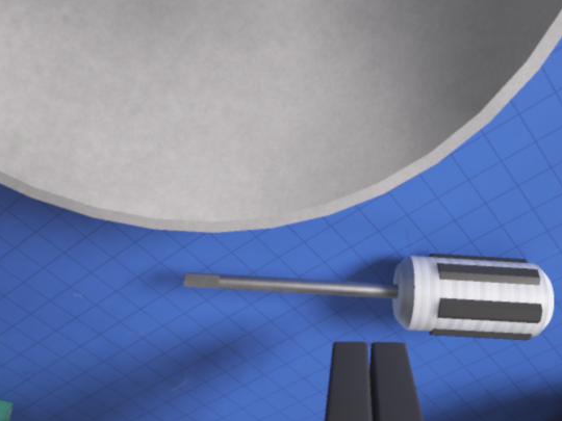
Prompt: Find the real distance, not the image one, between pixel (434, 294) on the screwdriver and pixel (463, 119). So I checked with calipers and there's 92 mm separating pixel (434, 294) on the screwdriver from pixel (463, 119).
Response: 92 mm

